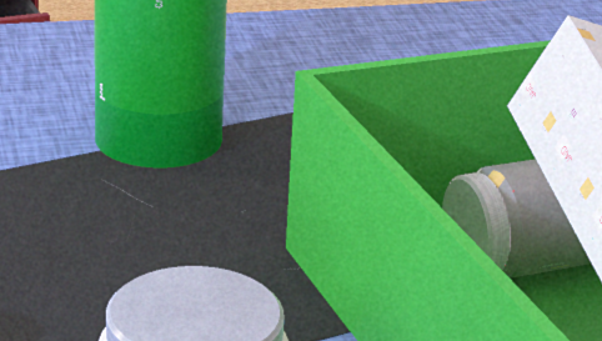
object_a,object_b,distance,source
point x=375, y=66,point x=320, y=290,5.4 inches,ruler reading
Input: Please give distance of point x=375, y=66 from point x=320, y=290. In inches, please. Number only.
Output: 5.4
